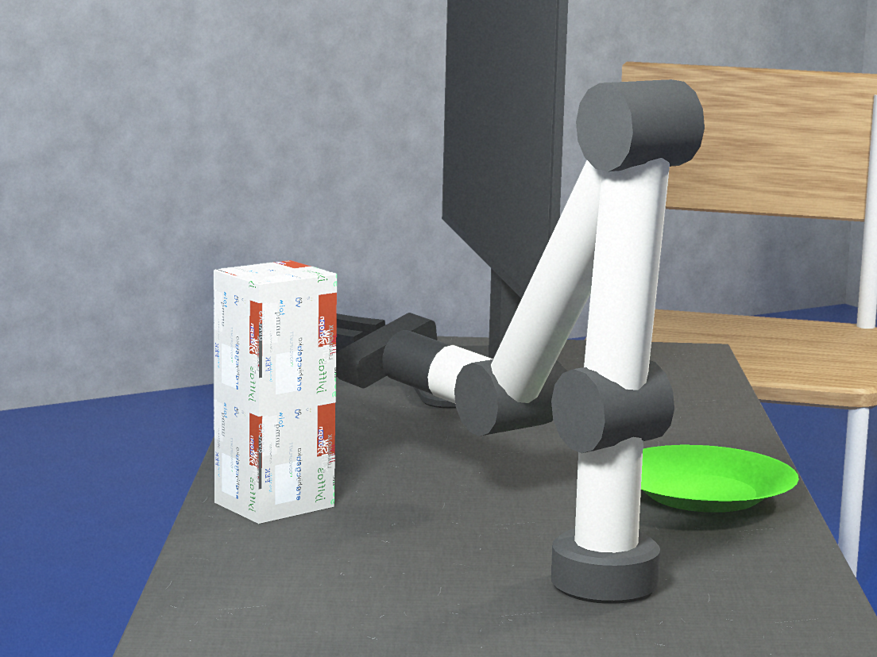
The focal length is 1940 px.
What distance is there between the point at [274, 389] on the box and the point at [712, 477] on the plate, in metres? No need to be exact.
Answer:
0.4m.
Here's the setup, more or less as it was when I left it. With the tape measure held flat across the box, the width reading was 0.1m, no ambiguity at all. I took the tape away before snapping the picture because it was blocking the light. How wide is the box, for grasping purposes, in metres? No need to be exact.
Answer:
0.1m.
